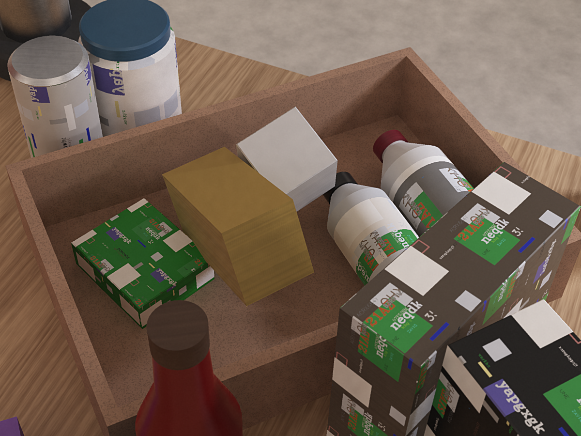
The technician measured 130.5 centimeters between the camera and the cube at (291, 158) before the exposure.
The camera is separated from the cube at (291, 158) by 130.5 centimeters.
